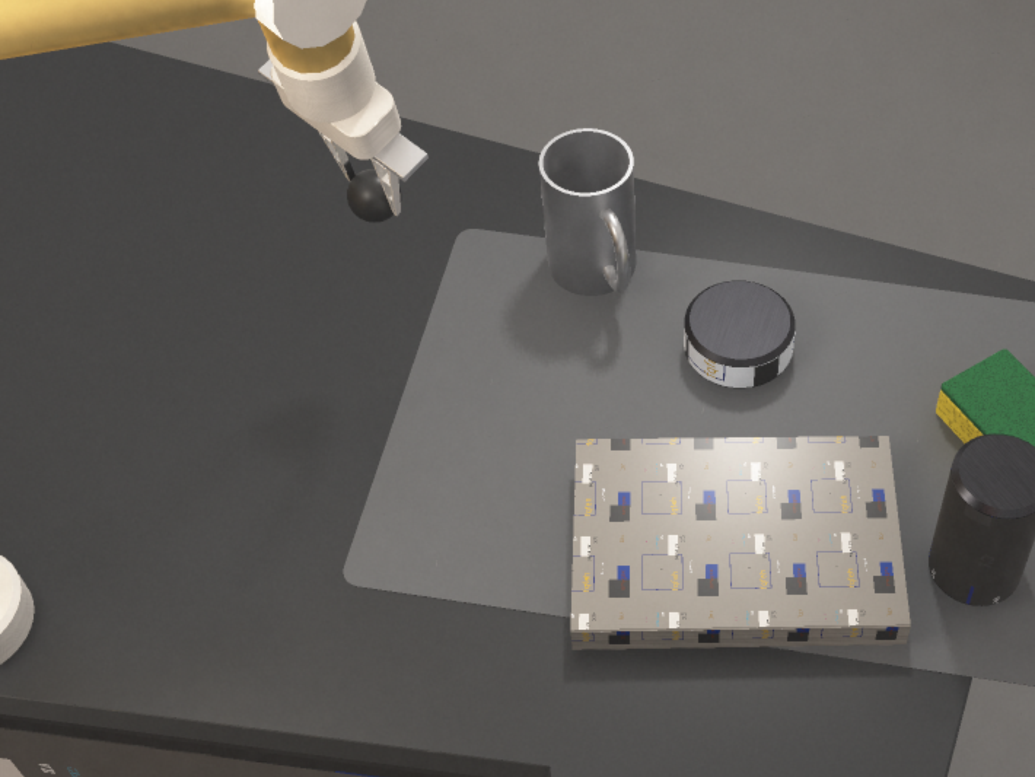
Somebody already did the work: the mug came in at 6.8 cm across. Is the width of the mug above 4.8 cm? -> yep
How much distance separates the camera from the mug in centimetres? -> 117.6 cm
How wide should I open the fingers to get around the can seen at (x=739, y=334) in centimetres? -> 8.2 cm
